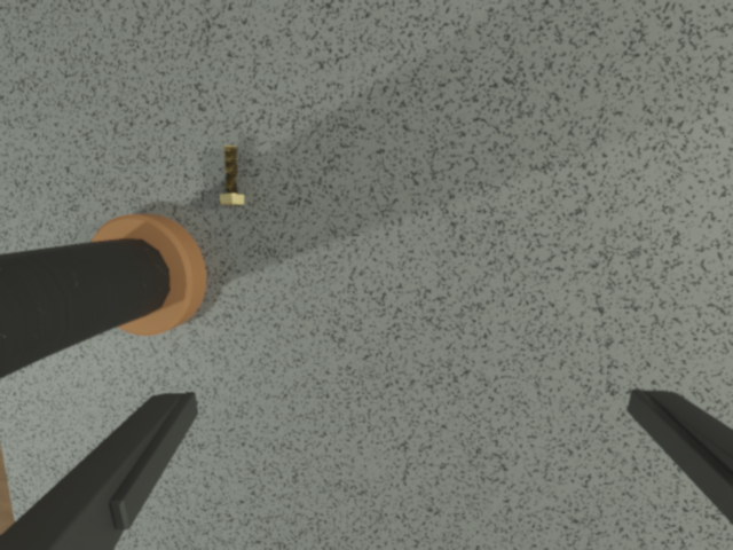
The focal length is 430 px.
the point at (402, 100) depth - 276 millimeters
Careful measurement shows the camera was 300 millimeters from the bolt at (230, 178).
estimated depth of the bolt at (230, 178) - 300 millimeters
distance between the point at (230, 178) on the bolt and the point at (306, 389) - 162 millimeters
